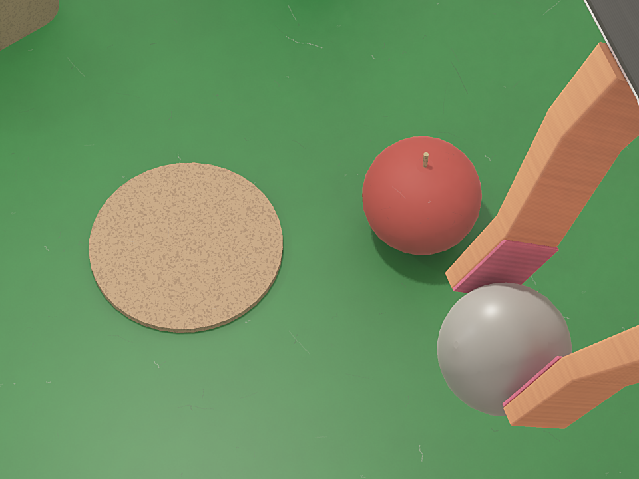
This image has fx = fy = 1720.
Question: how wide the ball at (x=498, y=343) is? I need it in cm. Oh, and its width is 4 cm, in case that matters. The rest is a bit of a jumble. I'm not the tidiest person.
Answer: 4cm

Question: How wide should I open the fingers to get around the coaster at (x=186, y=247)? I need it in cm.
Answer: 10.5cm

